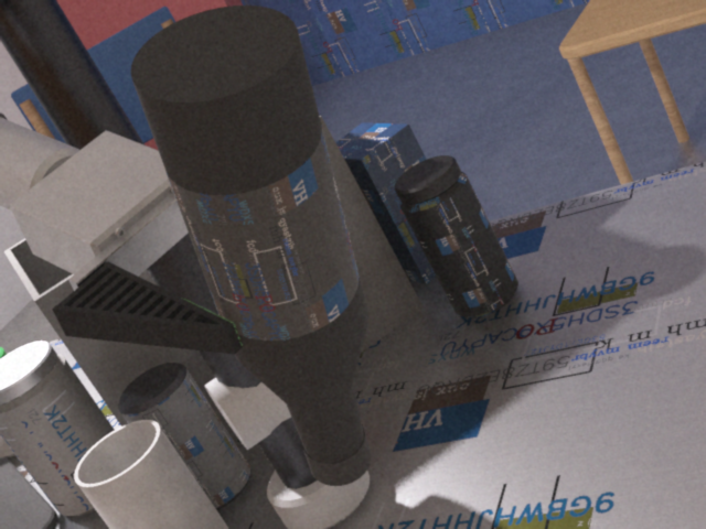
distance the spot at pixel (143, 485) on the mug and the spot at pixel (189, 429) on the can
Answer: 84 millimetres
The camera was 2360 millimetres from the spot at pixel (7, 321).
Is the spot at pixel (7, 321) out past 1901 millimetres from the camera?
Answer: Yes
